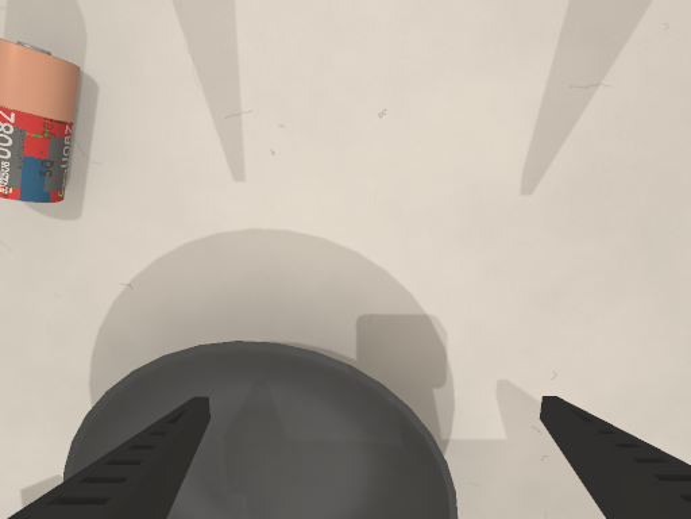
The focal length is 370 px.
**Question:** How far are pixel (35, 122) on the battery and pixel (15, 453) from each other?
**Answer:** about 6.3in

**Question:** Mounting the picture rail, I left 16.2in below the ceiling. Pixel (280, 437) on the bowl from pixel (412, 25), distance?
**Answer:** about 7in

